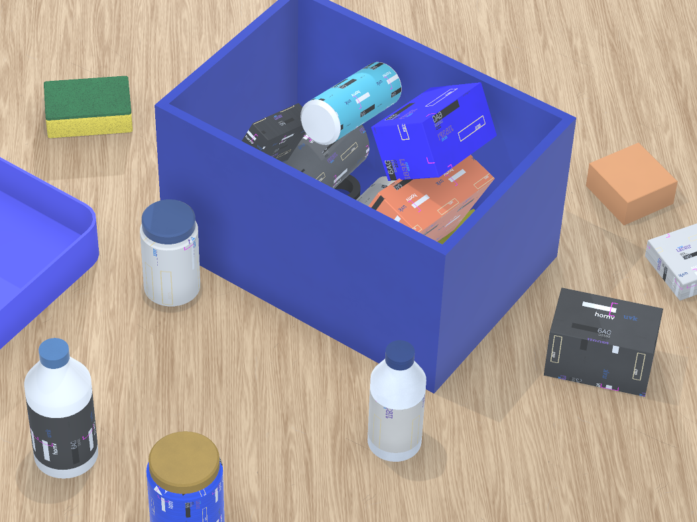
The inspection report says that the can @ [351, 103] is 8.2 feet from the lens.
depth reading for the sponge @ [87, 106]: 9 feet.
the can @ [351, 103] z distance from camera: 8.2 feet.
